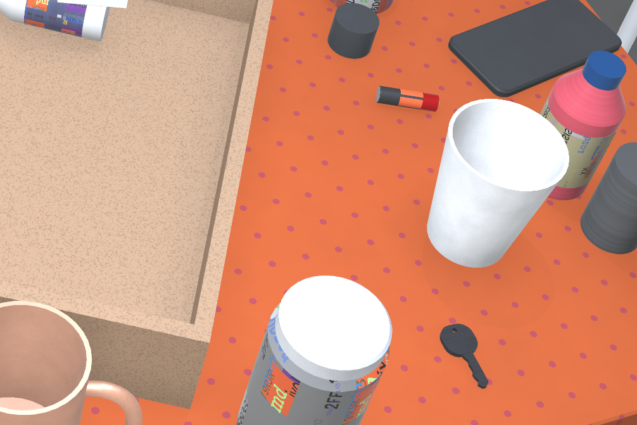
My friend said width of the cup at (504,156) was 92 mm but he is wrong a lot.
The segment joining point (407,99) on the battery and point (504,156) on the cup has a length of 121 mm.
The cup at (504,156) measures 81 mm across.
